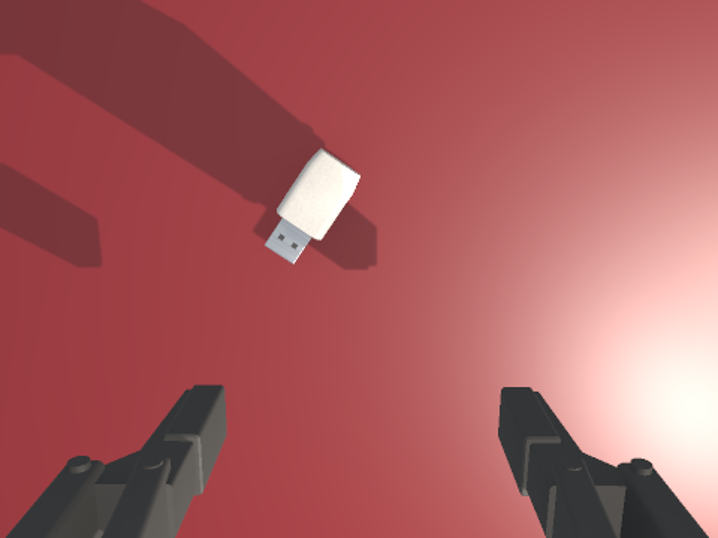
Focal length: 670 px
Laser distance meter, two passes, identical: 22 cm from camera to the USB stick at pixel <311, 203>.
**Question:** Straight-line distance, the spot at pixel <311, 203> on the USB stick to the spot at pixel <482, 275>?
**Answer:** 6.5 cm

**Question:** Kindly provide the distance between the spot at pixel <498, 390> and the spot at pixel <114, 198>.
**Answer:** 15.1 cm

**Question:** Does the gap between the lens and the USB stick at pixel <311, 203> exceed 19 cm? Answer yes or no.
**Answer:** yes

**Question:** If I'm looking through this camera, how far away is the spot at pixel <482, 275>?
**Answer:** 23.4 cm

